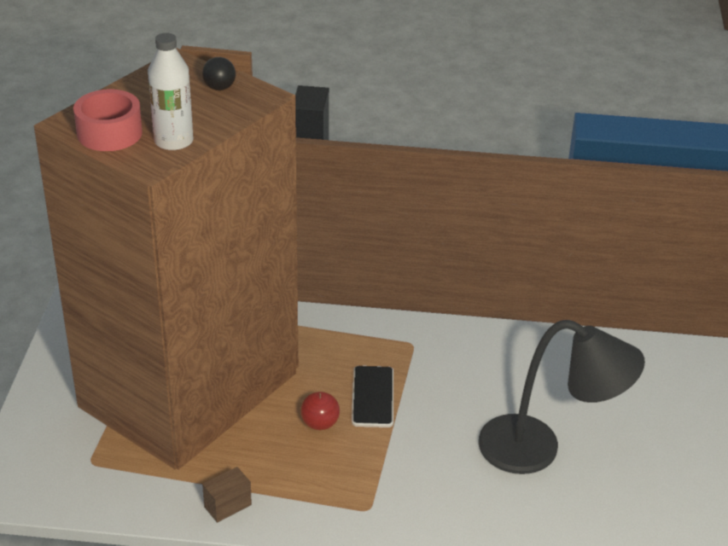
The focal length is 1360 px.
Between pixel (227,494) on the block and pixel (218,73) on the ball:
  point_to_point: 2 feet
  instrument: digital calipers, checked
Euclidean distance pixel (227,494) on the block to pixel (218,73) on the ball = 2 feet
